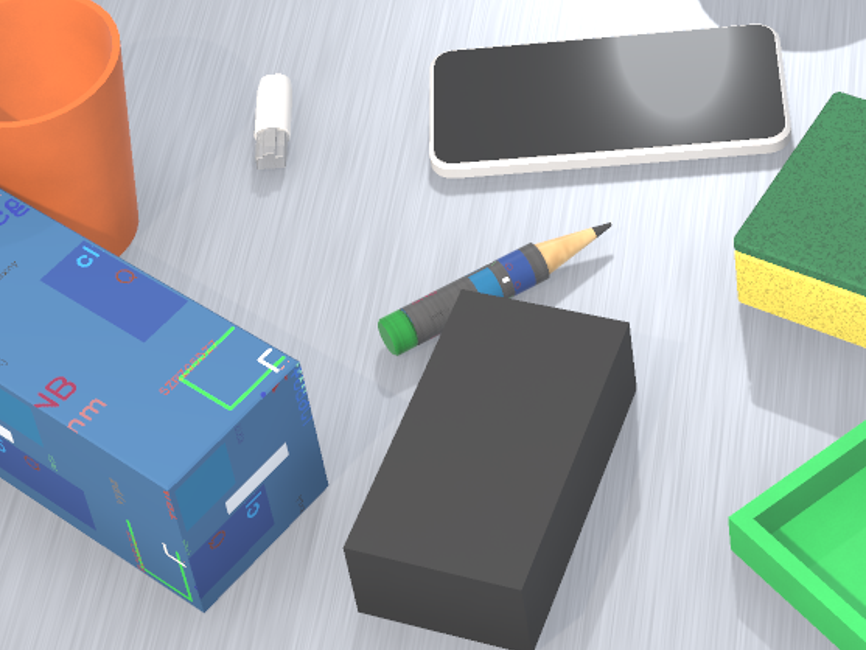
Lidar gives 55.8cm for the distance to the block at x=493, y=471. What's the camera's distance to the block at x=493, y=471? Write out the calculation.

Distance ≈ 55.8 cm (your figure)
Answer: 55.8 cm
